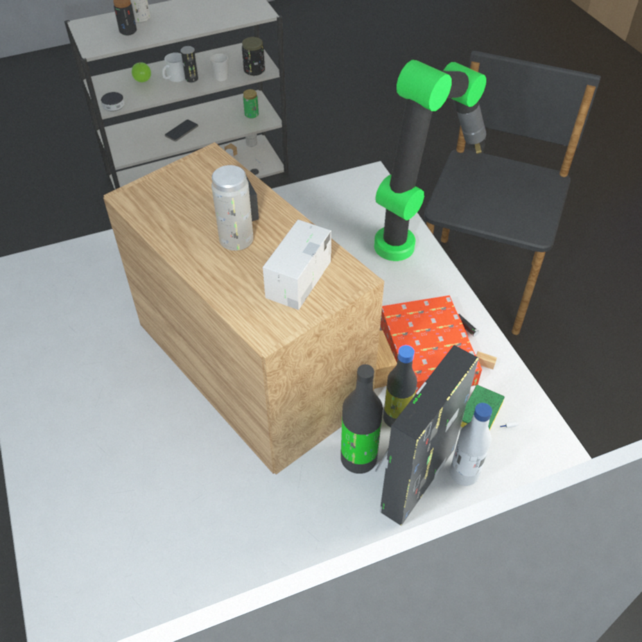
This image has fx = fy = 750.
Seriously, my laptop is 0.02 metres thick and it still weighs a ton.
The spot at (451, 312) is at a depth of 1.7 metres.
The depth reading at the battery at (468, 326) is 1.7 metres.
